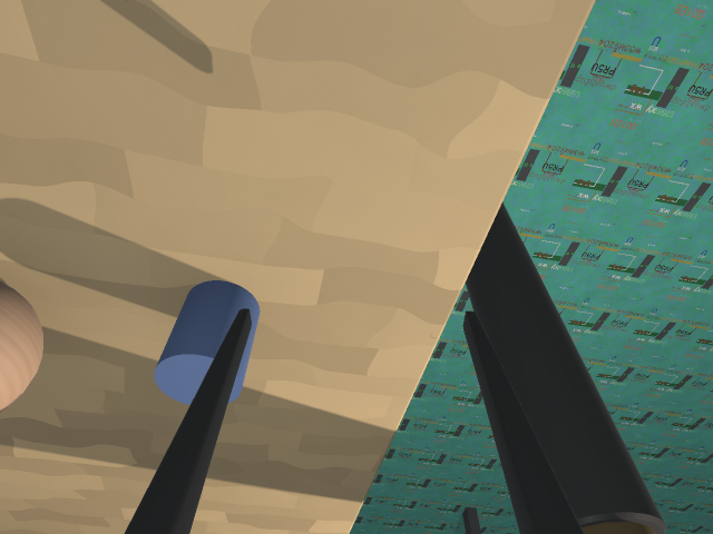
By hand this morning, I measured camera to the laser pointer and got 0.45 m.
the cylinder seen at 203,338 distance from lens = 0.174 m
